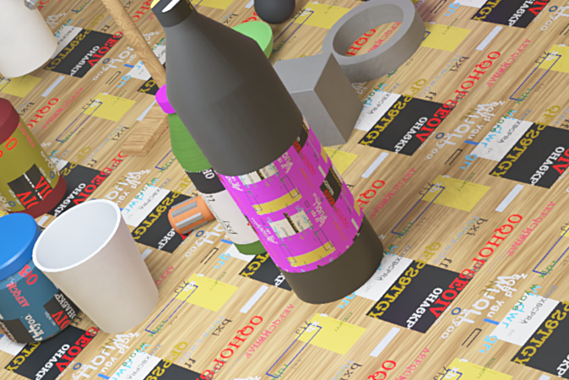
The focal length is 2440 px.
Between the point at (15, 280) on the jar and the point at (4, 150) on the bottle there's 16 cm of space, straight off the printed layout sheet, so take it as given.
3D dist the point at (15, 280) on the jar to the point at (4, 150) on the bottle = 16 cm
